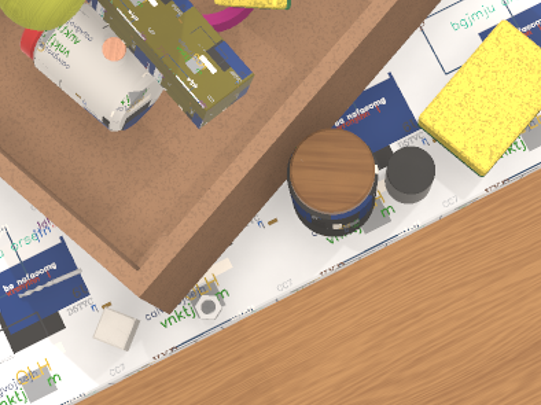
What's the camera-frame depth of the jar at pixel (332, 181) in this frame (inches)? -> 40.1 inches.
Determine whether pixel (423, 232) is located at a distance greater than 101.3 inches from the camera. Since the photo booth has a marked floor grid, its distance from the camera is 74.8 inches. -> No.
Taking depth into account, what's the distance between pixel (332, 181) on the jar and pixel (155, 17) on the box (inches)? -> 7.5 inches.
